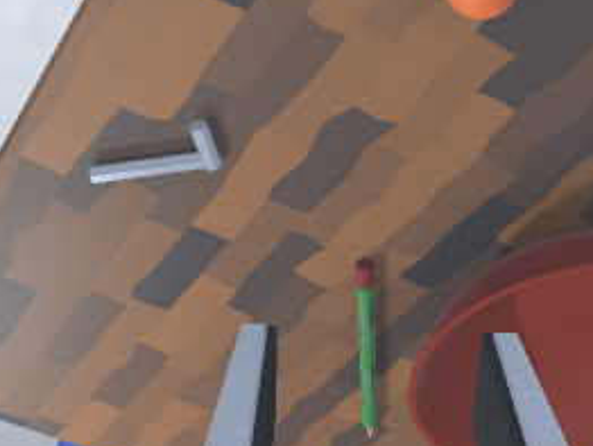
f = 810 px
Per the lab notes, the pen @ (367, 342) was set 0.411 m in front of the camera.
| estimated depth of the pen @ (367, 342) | 0.411 m |
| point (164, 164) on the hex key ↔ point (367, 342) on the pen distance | 0.144 m |
